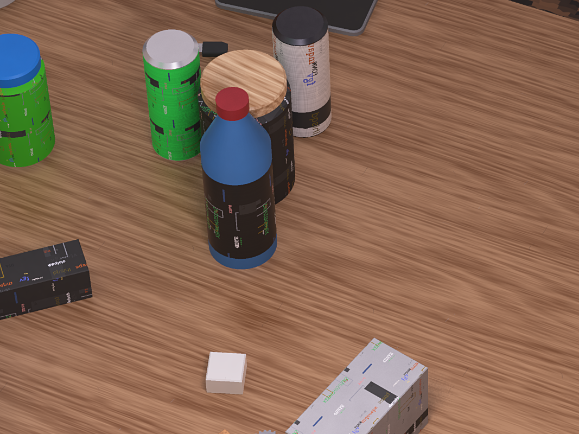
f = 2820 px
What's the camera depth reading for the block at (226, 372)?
2.53 meters
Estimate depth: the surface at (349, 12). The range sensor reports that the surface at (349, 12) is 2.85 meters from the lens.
2.85 meters
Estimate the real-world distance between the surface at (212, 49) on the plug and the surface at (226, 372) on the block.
0.43 meters
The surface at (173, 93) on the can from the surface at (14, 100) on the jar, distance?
0.15 meters
